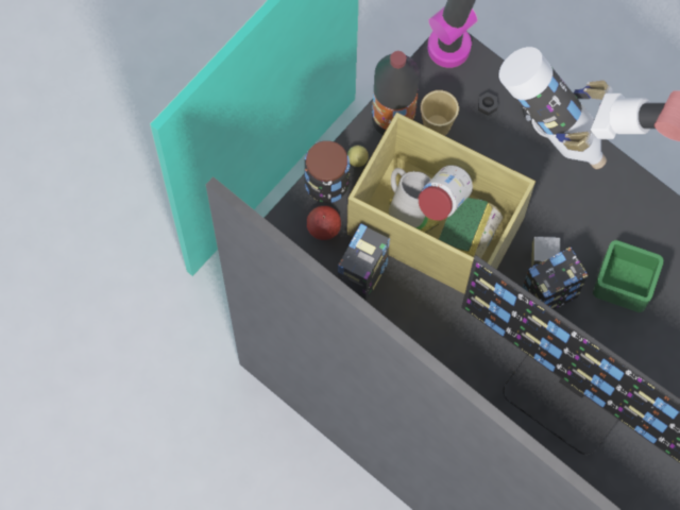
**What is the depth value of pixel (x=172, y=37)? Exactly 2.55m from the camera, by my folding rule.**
2.55m, as you mentioned.

